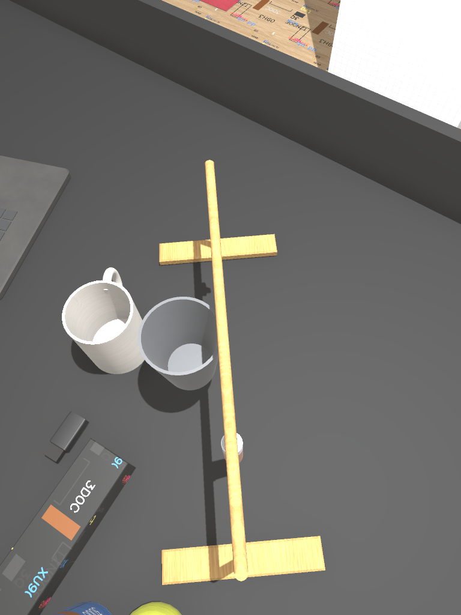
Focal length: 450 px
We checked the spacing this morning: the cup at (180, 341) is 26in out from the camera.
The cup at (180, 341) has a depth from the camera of 26in.
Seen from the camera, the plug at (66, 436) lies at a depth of 26in.
